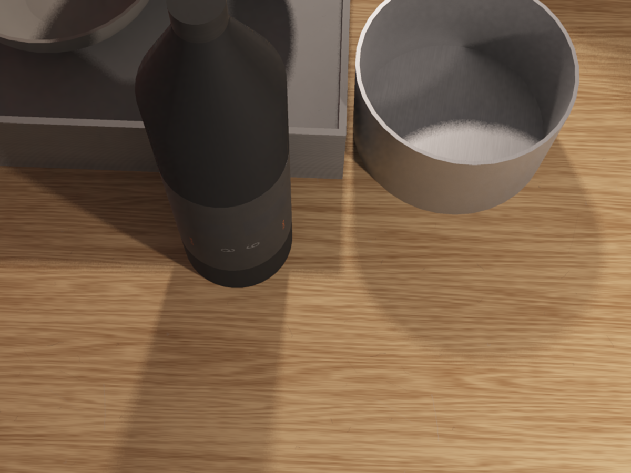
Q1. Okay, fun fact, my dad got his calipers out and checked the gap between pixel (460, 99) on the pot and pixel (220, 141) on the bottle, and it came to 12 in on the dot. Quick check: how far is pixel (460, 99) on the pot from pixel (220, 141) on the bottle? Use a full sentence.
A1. The 3D distance between pixel (460, 99) on the pot and pixel (220, 141) on the bottle comes to 12 in.

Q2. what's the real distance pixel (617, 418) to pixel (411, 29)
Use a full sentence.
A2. The distance from pixel (617, 418) to pixel (411, 29) is 12.6 in.

